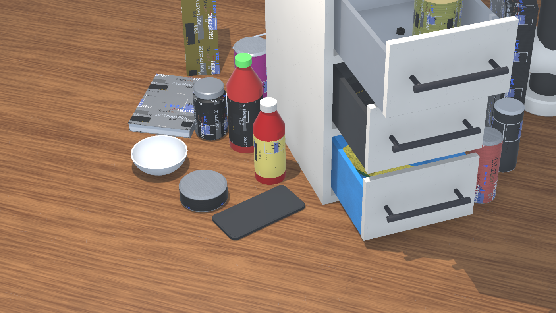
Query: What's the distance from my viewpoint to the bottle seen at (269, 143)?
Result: Its depth is about 1.85 m.
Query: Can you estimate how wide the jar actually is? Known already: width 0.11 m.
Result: 0.11 m wide.
